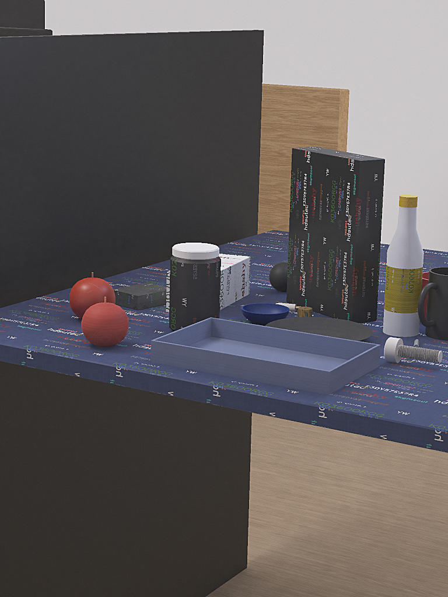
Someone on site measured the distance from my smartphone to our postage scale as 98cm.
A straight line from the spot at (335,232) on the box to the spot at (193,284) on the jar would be 29cm long.
